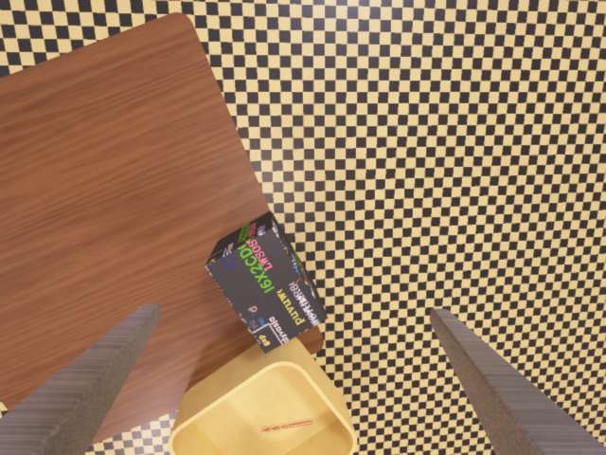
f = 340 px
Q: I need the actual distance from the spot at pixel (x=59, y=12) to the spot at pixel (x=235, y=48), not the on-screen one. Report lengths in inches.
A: Approximately 5.1 inches.
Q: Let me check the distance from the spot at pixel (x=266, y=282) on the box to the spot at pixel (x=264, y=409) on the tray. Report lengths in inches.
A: Approximately 6.9 inches.
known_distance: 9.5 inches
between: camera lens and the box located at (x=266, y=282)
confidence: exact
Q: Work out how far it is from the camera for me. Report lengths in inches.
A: 9.5 inches.
